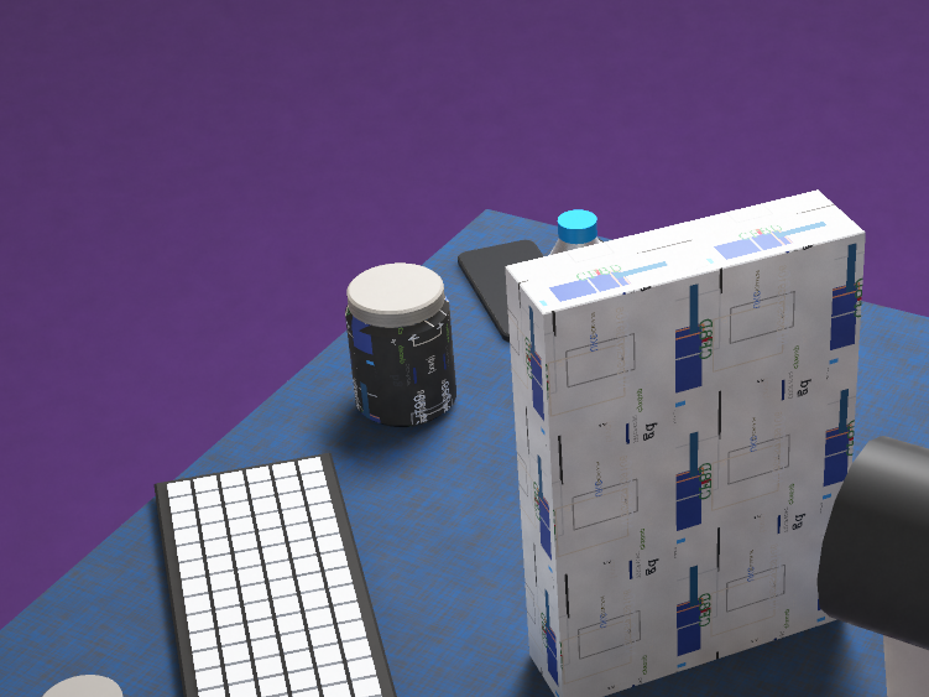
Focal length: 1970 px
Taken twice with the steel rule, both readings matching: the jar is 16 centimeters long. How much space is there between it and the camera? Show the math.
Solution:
Real size ≈ 16.0 cm (from the question)
Endpoints: (393, 263), (407, 426)
Apparent size = √((407 - 393)² + (426 - 263)²) = 164 px
Depth = focal length × real size / apparent size = 1970 × 16.0 / 164 = 192.2 cm
